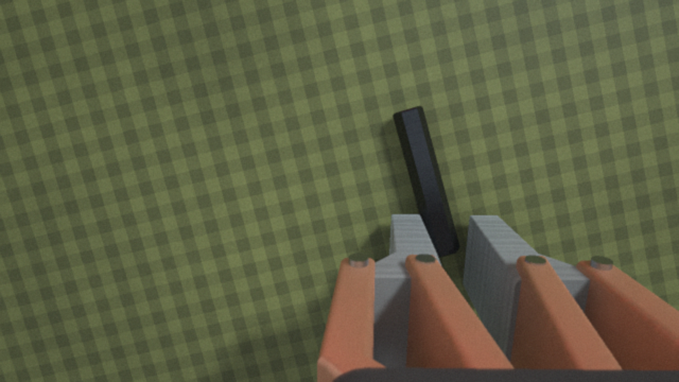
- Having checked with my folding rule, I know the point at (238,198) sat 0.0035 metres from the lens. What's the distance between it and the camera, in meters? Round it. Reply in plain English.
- About 0.15 metres, going by the photo. Is 0.0035 metres a typo?
